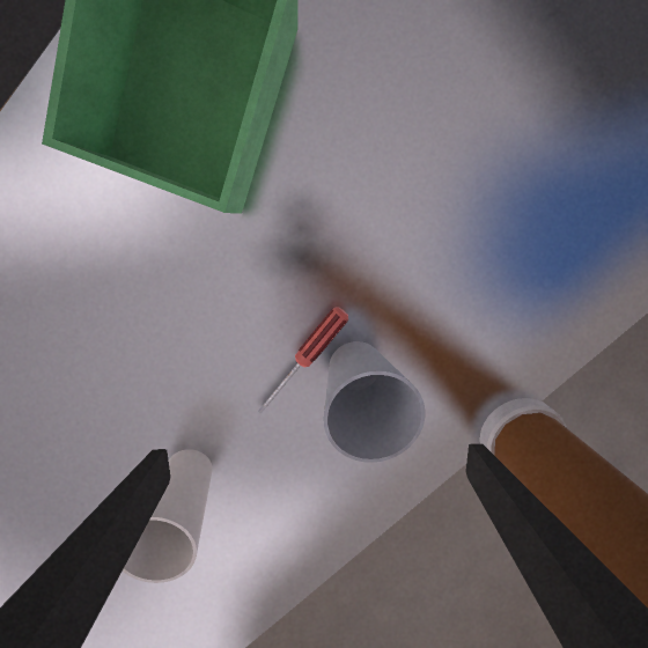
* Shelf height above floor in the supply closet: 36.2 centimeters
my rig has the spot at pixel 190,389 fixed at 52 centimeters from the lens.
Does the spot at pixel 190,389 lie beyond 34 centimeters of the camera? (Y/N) Y.
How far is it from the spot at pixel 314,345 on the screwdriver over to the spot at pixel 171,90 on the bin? The Euclidean distance from the spot at pixel 314,345 on the screwdriver to the spot at pixel 171,90 on the bin measures 33.5 centimeters.
